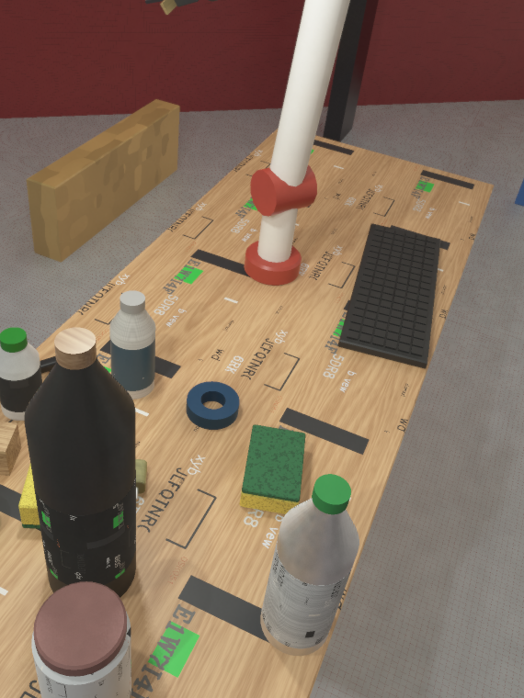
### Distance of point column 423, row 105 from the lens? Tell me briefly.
Somewhere near 351.2 cm.

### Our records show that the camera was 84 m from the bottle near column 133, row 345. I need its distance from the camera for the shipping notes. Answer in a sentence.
84 m can't be right. It looks like about 83.7 cm.

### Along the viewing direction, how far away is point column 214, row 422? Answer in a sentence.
I'd say 86.5 cm.

